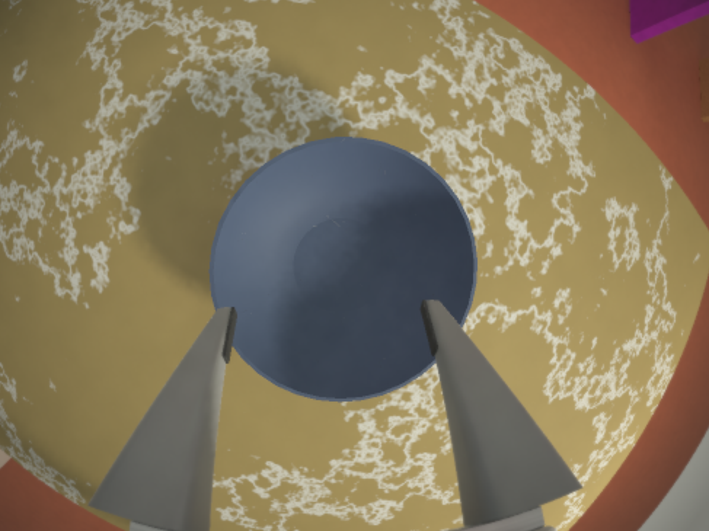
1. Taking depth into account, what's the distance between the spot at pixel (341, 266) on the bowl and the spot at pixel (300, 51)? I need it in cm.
18.5 cm
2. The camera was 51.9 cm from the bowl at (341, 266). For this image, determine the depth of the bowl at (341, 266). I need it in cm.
51.9 cm
